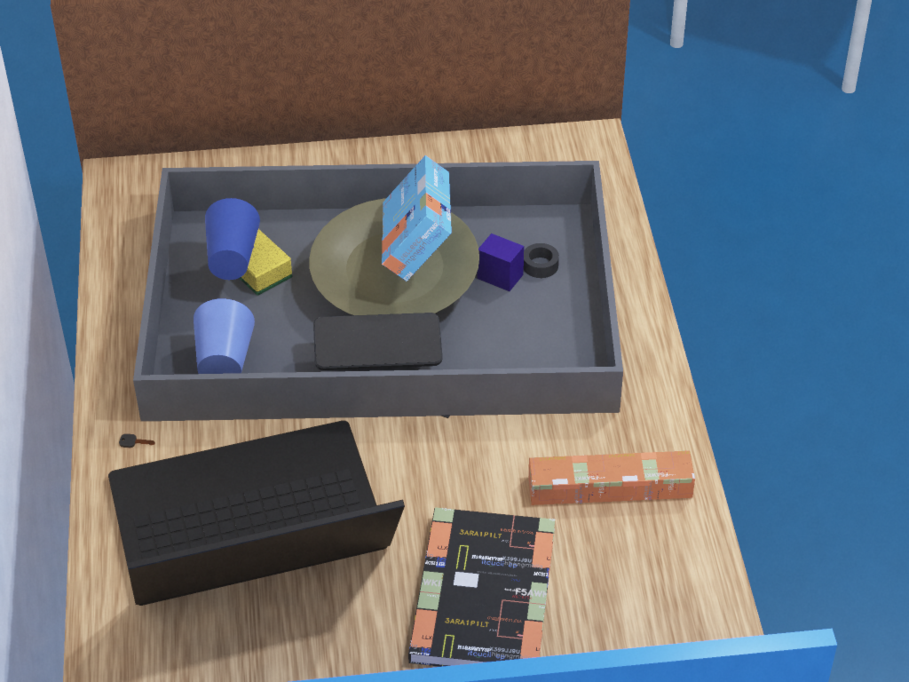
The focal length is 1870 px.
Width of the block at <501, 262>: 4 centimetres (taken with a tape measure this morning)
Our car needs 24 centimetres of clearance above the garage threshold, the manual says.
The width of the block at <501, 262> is 4 centimetres.
